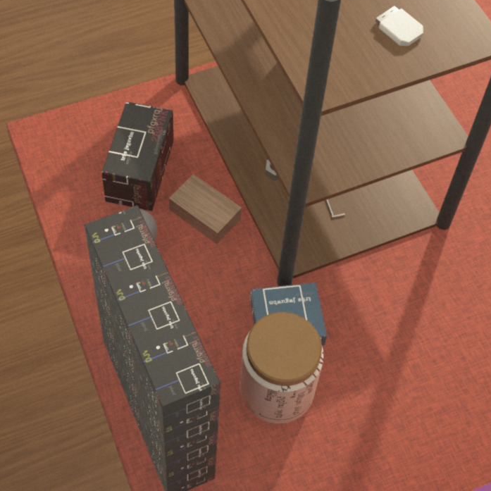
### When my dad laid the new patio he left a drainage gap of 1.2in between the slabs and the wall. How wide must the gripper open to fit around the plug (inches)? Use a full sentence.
Width-wise, the plug comes in at 1.7in.

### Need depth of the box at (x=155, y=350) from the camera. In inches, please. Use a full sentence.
The z-distance from the camera to the box at (x=155, y=350) is 36.2in.

